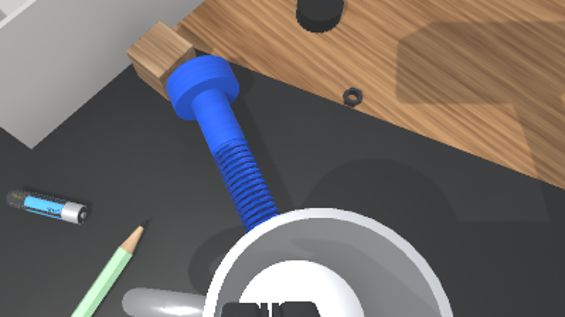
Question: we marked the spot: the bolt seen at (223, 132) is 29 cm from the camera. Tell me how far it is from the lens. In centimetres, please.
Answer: 29 cm

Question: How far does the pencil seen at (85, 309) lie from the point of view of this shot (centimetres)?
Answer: About 26.8 cm

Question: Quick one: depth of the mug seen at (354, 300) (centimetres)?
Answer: About 28.6 cm

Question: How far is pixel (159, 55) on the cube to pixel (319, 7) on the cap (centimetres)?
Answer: About 14 cm

